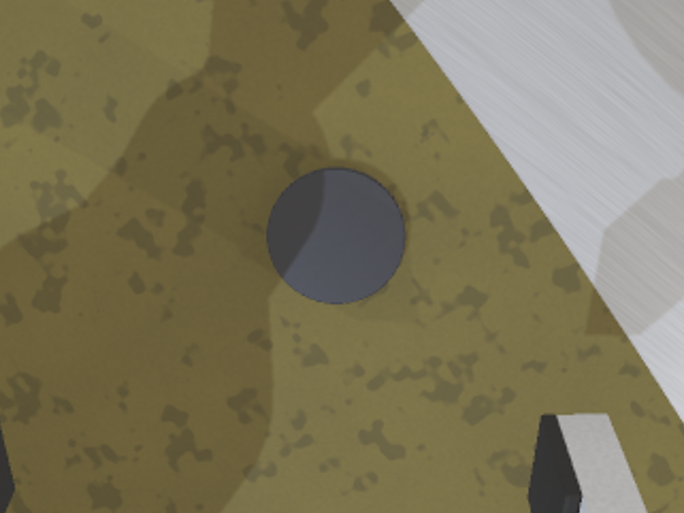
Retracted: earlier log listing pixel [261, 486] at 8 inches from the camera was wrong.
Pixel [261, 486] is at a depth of 6 inches.
